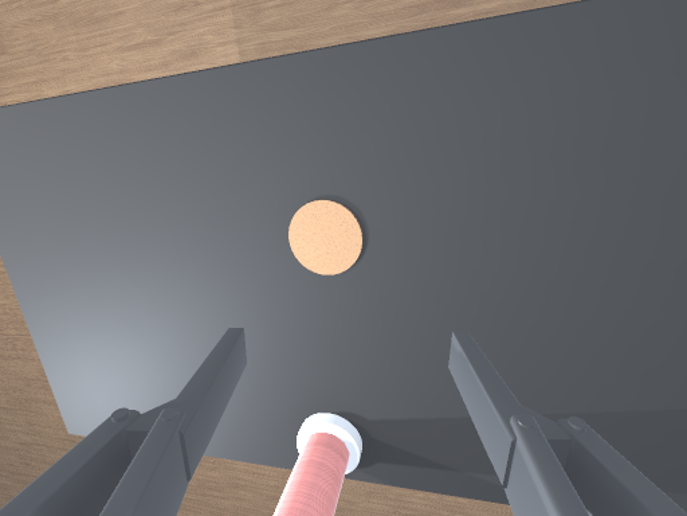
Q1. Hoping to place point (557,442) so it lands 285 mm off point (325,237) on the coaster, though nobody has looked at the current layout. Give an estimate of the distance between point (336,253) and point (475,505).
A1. Measured in 3D, the distance from point (336,253) to point (475,505) is 1657 mm.

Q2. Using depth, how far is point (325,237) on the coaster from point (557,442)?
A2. Measured point to point, point (325,237) on the coaster and point (557,442) are 314 mm apart.

